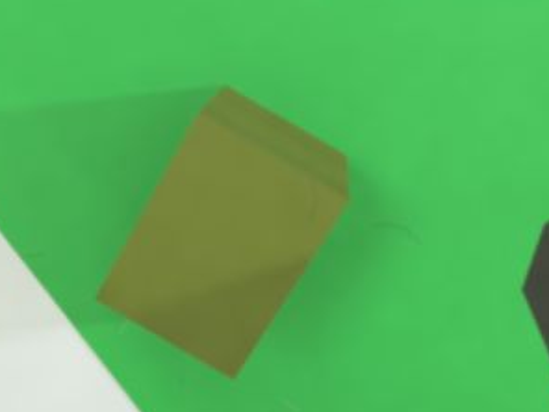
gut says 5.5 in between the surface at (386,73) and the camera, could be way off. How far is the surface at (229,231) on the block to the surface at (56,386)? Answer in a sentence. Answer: The Euclidean distance from the surface at (229,231) on the block to the surface at (56,386) measures 3 in.
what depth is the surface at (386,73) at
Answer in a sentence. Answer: In camera coordinates, the surface at (386,73) has a depth of 5.4 in.
